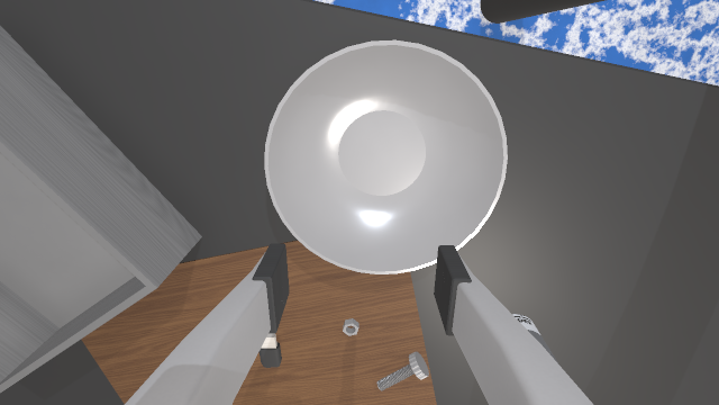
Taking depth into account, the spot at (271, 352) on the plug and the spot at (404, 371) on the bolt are 154 millimeters apart.
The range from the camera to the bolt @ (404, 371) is 410 millimeters.
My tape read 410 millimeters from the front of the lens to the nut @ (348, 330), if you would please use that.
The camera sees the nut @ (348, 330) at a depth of 410 millimeters.
